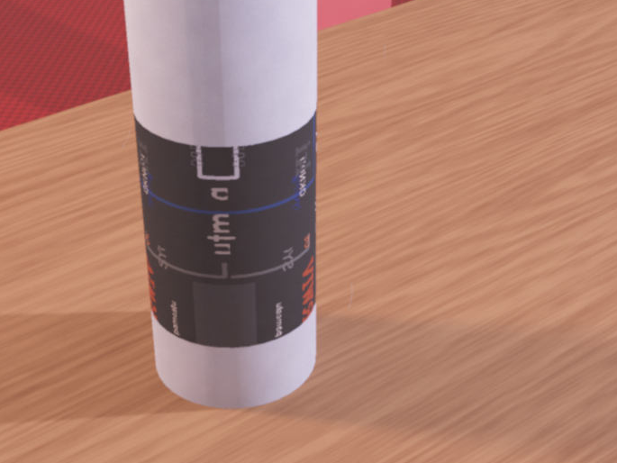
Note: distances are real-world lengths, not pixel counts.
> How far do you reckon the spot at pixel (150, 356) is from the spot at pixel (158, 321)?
1.9 inches
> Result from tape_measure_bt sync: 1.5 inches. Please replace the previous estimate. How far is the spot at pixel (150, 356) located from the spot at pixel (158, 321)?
1.5 inches
